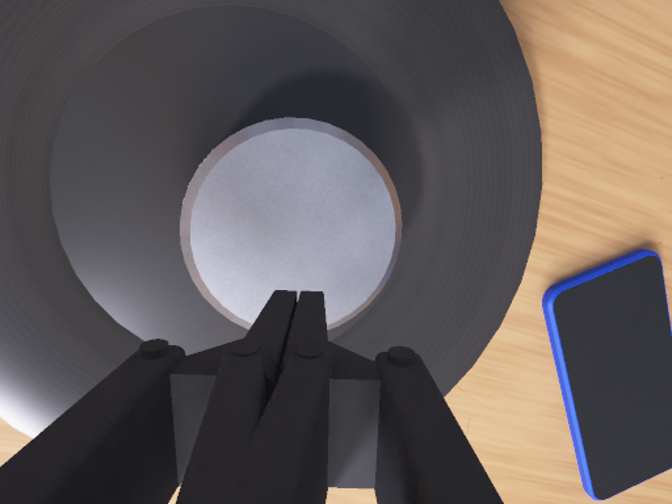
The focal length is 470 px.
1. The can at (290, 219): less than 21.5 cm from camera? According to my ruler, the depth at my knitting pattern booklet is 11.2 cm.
Yep
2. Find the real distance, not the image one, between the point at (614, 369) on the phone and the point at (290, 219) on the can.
About 20.4 cm
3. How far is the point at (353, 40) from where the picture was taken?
About 19.6 cm
